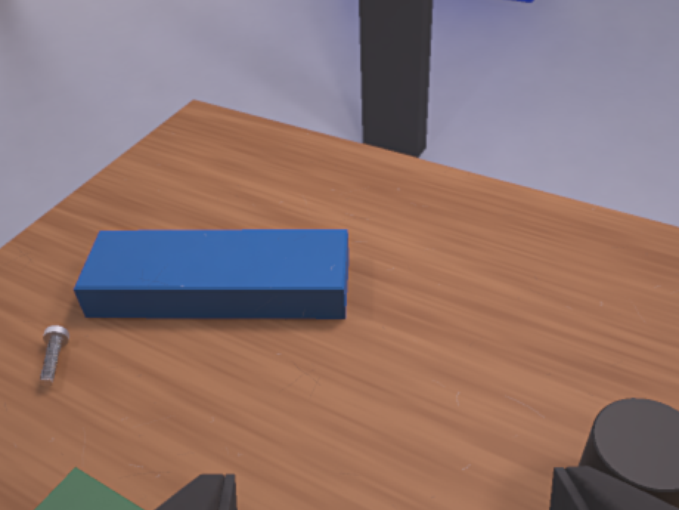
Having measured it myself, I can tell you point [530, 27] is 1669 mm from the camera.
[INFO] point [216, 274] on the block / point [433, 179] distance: 122 mm
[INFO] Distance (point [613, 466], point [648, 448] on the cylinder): 12 mm
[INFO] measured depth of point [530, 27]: 1669 mm
